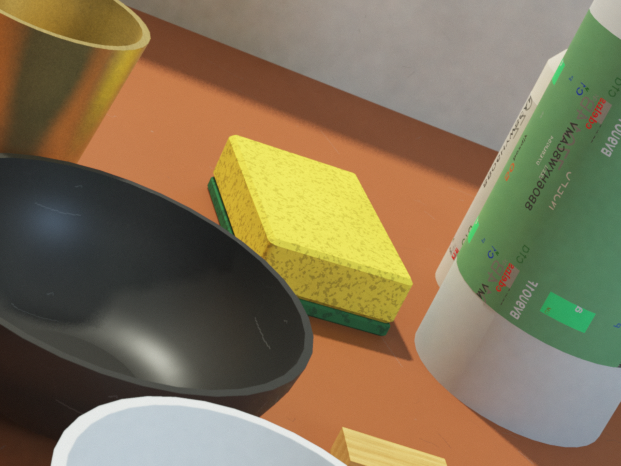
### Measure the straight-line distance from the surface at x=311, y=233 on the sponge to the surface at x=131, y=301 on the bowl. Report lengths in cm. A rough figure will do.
11

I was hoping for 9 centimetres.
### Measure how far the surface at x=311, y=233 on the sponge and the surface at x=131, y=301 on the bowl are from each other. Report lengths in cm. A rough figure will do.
11

